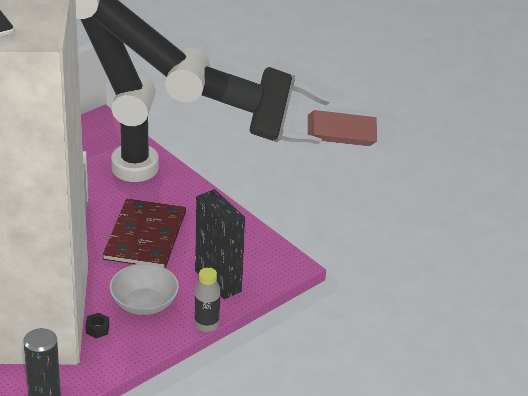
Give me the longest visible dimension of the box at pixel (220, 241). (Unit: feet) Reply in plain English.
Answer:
Estimated 0.5 feet.
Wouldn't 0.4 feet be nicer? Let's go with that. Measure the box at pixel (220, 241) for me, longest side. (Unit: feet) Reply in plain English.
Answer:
Around 0.5 feet, longest side.
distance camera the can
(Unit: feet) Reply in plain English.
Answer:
7.2 feet from the camera.
